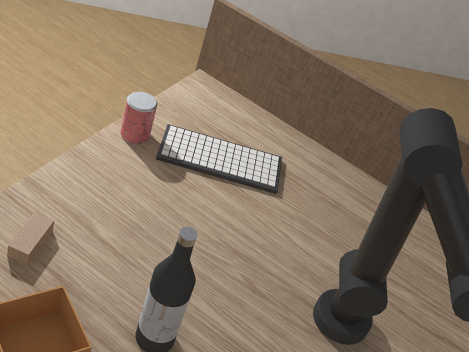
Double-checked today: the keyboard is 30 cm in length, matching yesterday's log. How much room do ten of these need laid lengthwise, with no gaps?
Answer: 300 cm.
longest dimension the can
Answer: ~13 cm.
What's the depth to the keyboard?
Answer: ~182 cm.
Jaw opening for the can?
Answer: ~7 cm.
